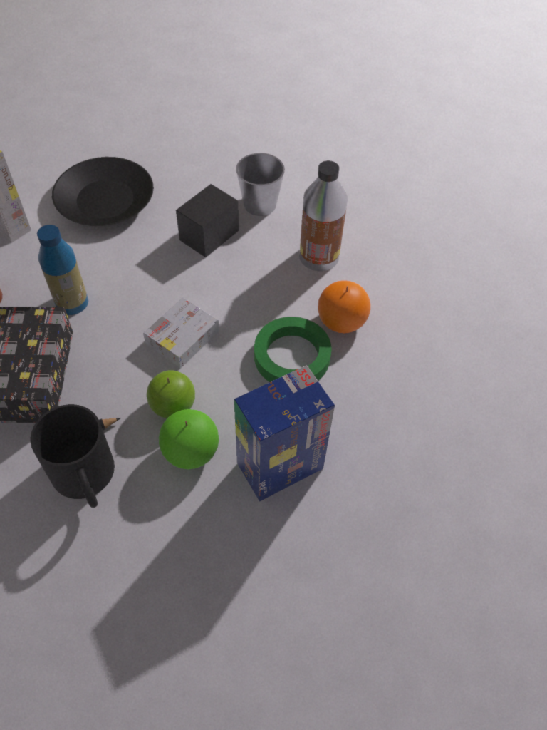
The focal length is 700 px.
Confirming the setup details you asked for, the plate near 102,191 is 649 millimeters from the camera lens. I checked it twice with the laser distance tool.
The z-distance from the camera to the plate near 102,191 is 649 millimeters.
